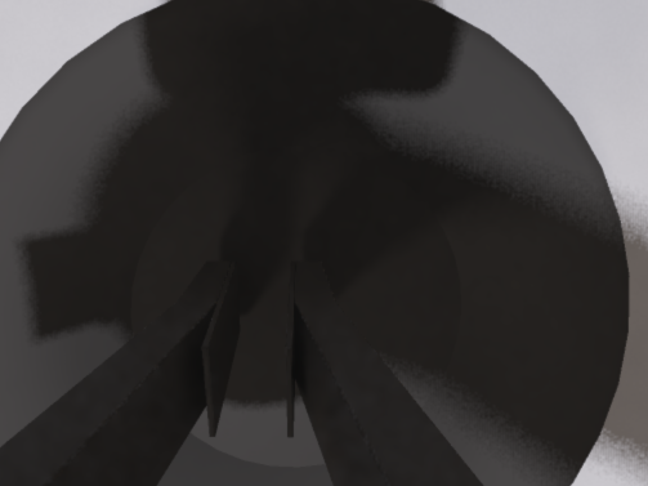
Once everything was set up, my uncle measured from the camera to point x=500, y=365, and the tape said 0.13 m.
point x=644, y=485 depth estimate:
0.155 m
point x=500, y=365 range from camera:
0.13 m
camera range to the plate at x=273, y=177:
0.119 m
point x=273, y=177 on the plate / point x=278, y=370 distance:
0.052 m
